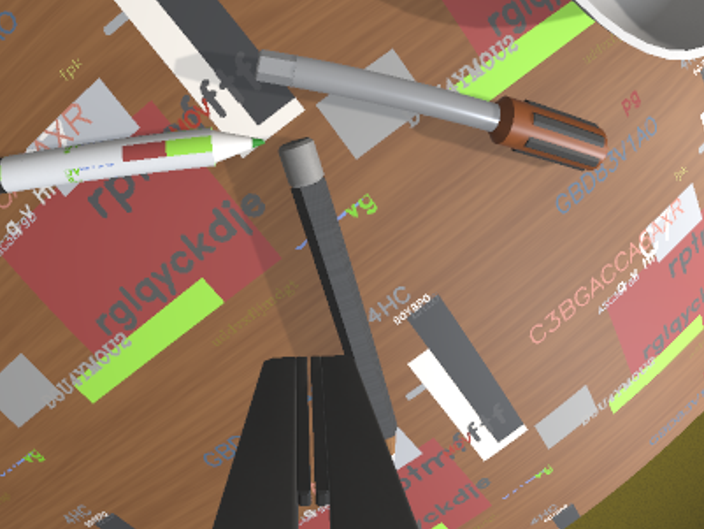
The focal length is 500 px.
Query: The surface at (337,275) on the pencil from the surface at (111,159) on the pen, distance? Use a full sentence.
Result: Going straight from the surface at (337,275) on the pencil to the surface at (111,159) on the pen covers 7.4cm.
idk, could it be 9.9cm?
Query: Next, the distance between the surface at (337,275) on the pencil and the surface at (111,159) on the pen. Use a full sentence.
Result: The 3D distance between the surface at (337,275) on the pencil and the surface at (111,159) on the pen comes to 7.4cm.
